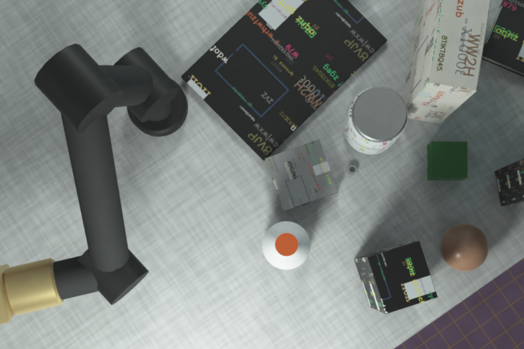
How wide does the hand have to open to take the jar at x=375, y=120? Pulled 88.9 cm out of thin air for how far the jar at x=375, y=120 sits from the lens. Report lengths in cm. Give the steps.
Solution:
Depth ≈ 126.5 cm
Edges: (354, 99), (395, 140)
Span in pixels = sqrt((395 - 354)^2 + (140 - 99)^2) = 58 px
Focal length ≈ 960 px
Real span = depth * span in pixels / focal length = 126.5 * 58 / 960 = 7.6 cm
